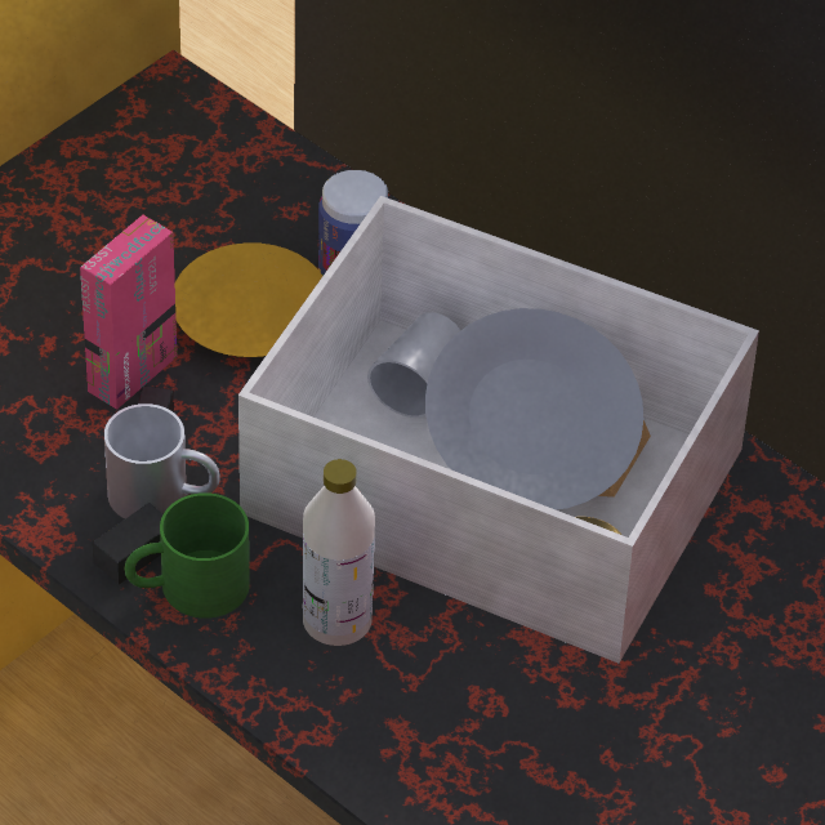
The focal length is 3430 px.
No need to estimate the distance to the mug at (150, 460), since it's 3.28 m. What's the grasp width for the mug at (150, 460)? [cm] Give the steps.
Distance ~ 328.0 cm (from the question)
Opposite edges: (106, 463), (201, 453)
Span in pixels = sqrt((201 - 106)**2 + (463 - 453)**2) = 96 px
True span = distance * span in pixels / focal length = 328.0 * 96 / 3430 = 9.2 cm
